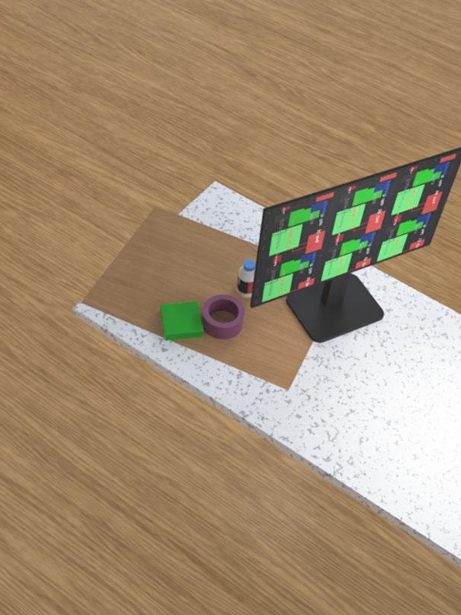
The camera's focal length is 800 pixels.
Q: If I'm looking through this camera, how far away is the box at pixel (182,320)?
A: It's 2 m away.
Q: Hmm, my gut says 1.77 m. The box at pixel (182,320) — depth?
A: Somewhere near 2 m.
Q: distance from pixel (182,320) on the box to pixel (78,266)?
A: Around 1.45 m, point to point.
